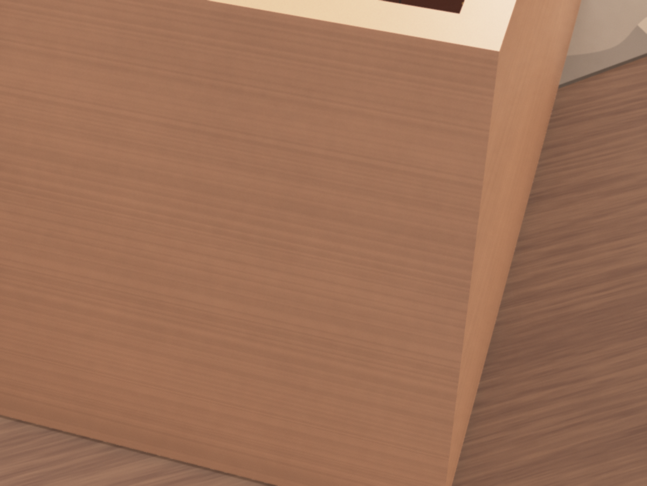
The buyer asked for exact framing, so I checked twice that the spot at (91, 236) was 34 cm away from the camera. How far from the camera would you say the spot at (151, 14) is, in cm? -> 28 cm
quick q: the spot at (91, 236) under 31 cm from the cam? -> No
